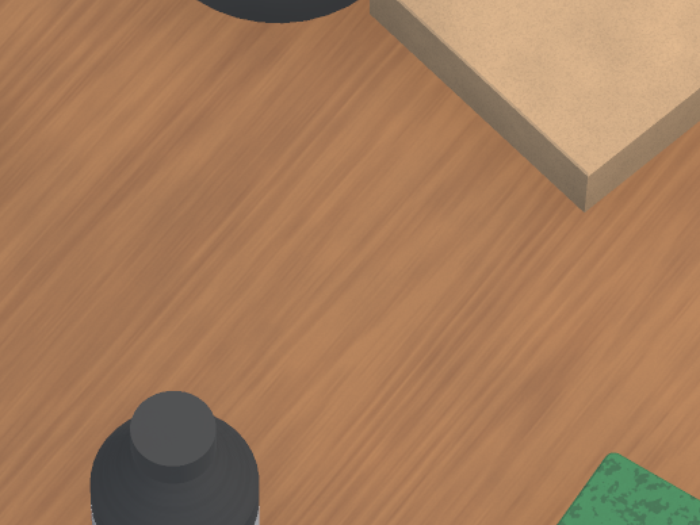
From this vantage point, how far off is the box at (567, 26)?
2.09 m
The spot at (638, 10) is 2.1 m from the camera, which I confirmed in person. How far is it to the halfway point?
1.05 m
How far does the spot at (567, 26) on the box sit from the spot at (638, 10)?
0.03 m
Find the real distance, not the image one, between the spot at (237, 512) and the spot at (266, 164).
0.22 m
